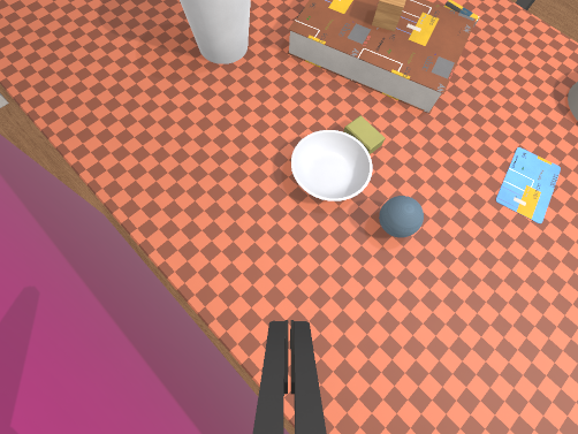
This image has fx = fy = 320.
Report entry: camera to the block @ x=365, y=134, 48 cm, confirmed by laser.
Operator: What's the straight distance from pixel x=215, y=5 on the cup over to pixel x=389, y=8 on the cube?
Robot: Around 26 cm
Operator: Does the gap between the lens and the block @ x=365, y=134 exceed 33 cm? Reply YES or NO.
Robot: YES
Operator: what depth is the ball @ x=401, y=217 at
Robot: Around 40 cm
